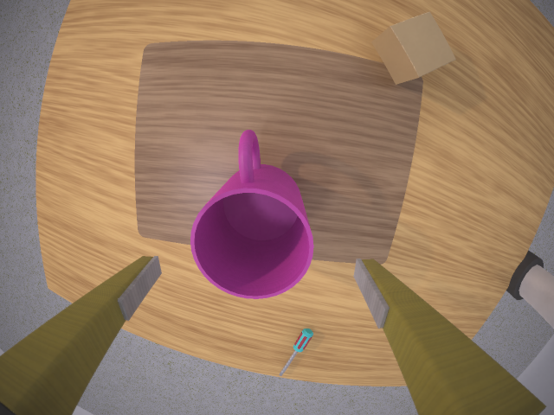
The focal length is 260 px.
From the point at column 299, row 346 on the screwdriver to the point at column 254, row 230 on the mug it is 18.3 cm.
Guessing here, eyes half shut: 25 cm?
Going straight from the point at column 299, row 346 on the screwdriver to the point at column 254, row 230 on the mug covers 18.3 cm.
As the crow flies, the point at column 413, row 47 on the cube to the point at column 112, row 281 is 26.9 cm.
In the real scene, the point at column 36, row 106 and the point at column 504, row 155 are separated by 214.1 cm, point to point.
